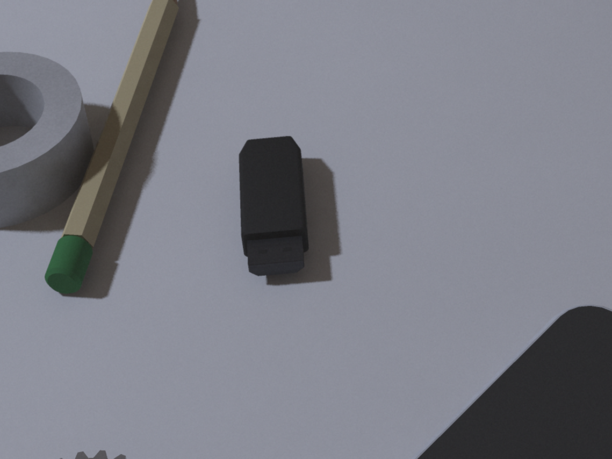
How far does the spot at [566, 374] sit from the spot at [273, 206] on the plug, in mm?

~90 millimetres.

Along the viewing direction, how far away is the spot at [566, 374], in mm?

~341 millimetres.

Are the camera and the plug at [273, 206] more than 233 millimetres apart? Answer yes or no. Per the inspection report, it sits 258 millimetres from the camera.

Yes.

